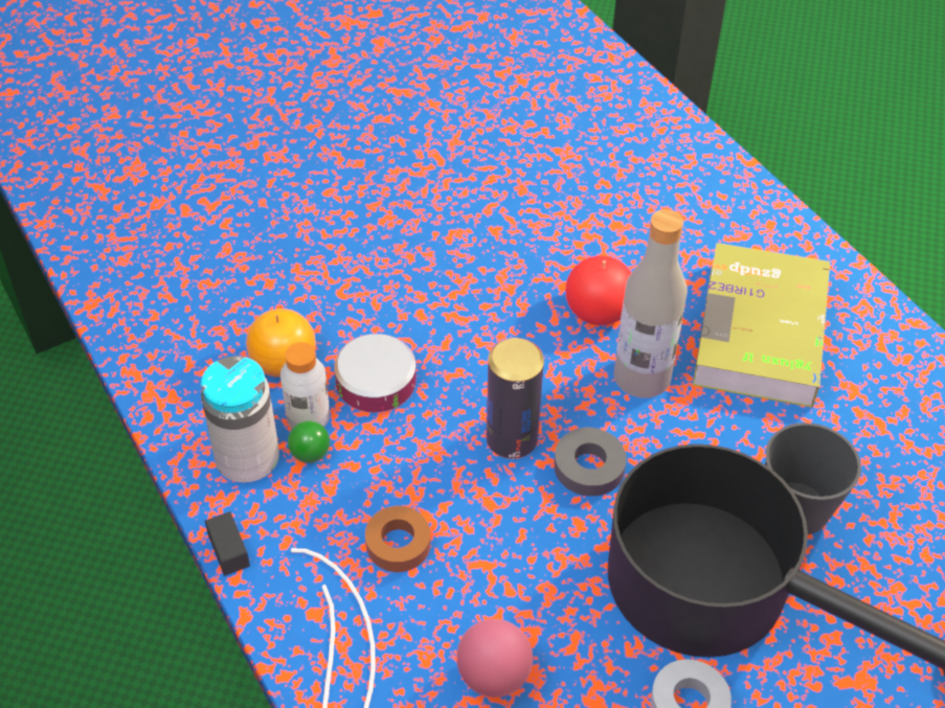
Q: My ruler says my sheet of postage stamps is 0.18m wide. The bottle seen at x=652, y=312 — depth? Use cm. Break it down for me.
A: Real span ≈ 5.7 cm
Opposite edges: (624, 298), (683, 308)
Apparent span = √((683 − 624)² + (308 − 298)²) = 60 px
Focal length ≈ 1380 px
Depth = focal length × real span / apparent span = 1380 × 5.7 / 60 = 131.1 cm
